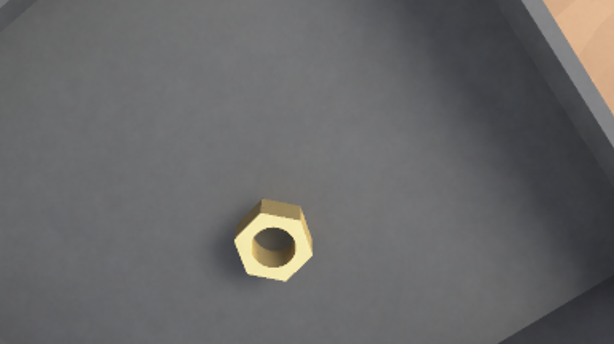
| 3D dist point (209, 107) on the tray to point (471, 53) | 4 inches. |
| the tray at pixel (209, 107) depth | 10 inches. |
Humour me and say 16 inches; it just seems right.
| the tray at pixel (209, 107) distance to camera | 10 inches. |
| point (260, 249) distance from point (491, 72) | 4 inches. |
